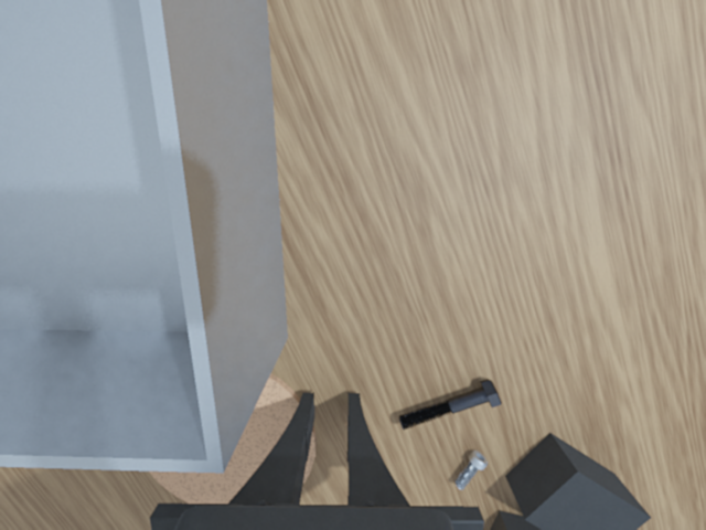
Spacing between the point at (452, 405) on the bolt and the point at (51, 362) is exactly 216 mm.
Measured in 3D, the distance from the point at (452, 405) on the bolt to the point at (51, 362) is 216 mm.
